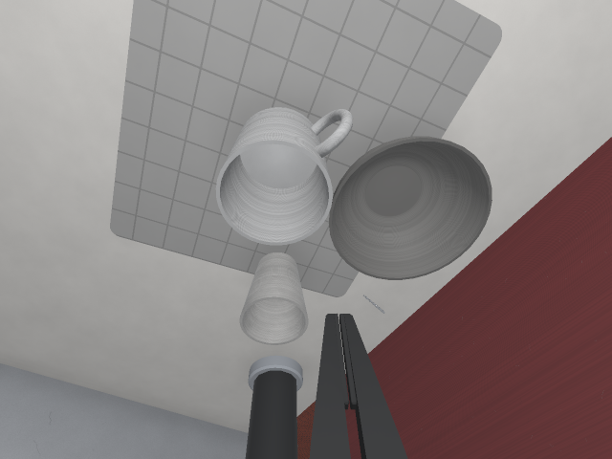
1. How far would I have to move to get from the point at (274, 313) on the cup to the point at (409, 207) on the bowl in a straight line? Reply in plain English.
It's about 8.1 in.
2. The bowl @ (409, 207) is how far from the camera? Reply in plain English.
Its depth is about 15.1 in.
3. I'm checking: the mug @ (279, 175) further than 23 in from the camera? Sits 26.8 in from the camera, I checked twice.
yes
